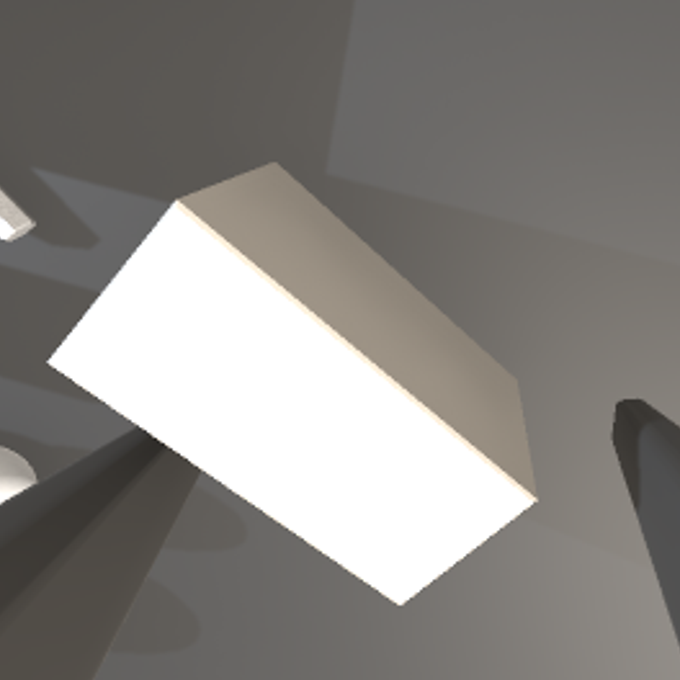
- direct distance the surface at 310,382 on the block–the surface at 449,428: 2.2 cm
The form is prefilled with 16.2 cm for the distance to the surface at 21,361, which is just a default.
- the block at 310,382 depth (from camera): 8.5 cm
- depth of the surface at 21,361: 14.8 cm
